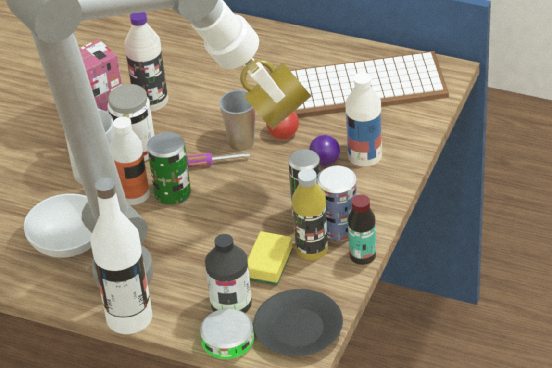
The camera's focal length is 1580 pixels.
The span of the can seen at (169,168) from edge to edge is 0.06 m.
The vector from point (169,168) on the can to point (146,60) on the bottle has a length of 0.27 m.
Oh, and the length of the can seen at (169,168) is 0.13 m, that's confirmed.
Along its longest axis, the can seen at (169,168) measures 0.13 m.
